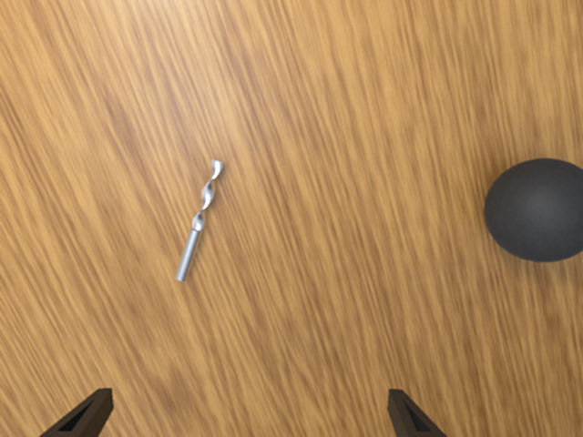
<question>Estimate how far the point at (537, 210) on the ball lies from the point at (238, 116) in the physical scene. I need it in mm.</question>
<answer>163 mm</answer>
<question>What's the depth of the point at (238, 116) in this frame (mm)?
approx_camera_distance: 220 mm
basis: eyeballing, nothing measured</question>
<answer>236 mm</answer>
